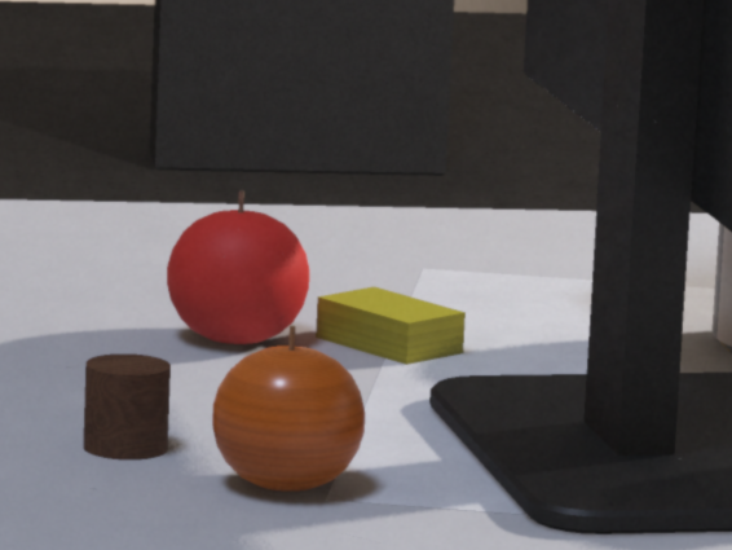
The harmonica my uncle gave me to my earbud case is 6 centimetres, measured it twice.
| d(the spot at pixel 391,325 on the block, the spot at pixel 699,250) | 31 centimetres |
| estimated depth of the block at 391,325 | 214 centimetres |
